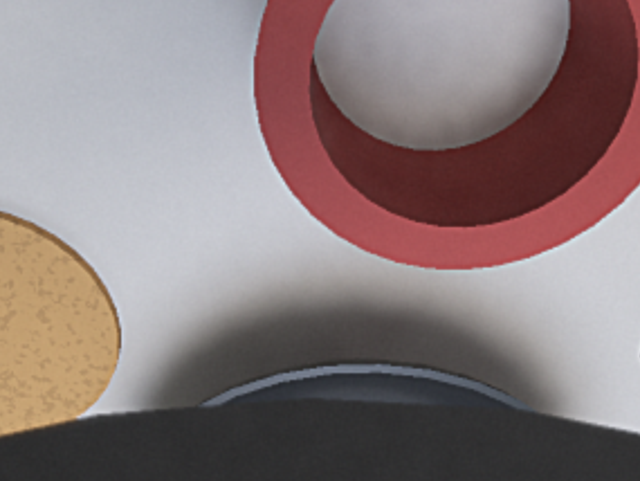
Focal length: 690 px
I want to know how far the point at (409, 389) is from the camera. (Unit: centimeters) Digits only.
26.1
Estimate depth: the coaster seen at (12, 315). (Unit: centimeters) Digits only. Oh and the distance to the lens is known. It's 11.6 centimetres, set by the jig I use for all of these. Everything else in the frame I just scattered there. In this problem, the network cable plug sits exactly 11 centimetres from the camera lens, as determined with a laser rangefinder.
11.6
